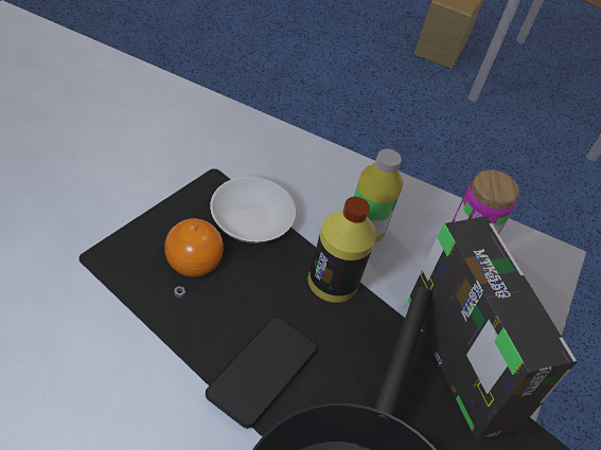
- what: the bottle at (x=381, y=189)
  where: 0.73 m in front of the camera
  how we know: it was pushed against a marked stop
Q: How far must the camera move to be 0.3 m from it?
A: 0.43 m.
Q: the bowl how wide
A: 0.08 m.
